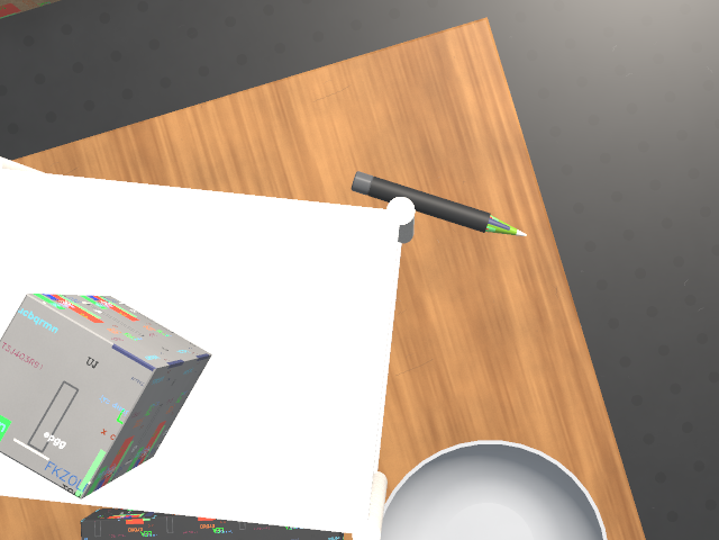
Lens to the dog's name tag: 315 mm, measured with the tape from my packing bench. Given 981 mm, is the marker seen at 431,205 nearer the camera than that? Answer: nope
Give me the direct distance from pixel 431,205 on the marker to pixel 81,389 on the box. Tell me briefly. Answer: About 513 mm, straight-line.
